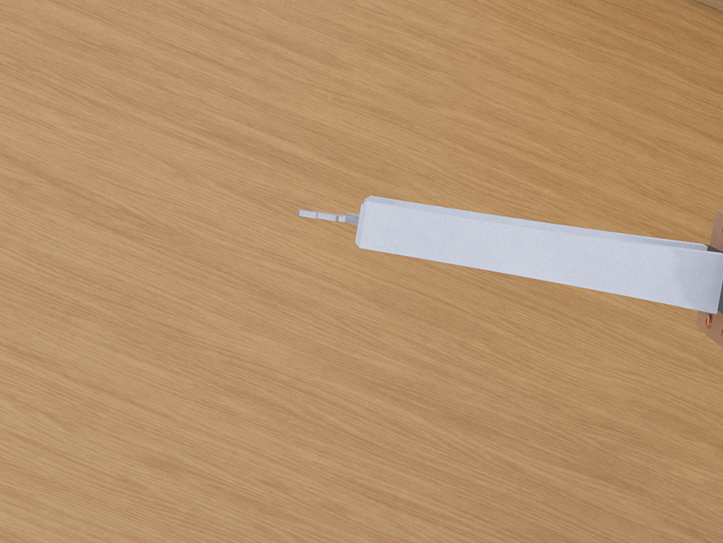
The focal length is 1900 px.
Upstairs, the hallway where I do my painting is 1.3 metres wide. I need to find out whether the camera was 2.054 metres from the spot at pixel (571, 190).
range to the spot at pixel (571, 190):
2.315 metres
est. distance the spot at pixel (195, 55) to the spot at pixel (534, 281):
0.493 metres
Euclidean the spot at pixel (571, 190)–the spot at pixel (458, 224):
1.718 metres
